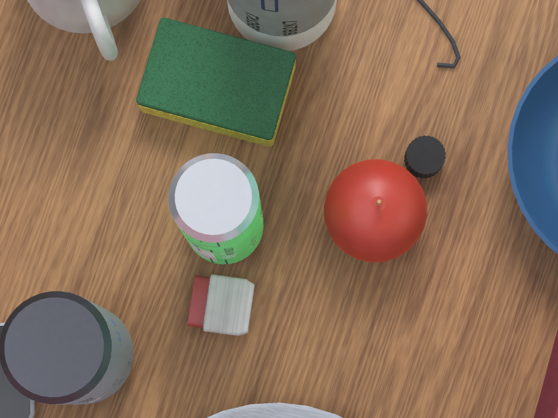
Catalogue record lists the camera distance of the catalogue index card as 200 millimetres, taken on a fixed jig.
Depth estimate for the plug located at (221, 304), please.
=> 919 millimetres
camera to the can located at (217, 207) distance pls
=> 805 millimetres
